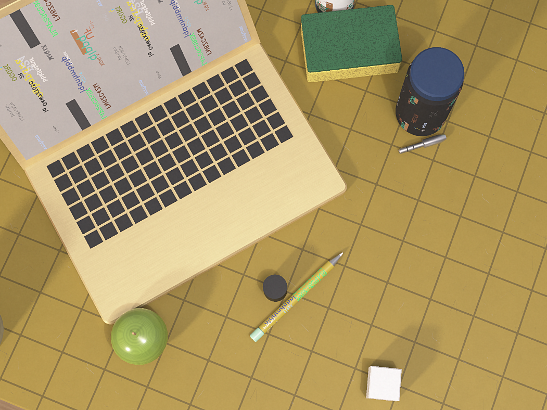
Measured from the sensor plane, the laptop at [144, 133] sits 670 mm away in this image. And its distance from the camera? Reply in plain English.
670 mm.
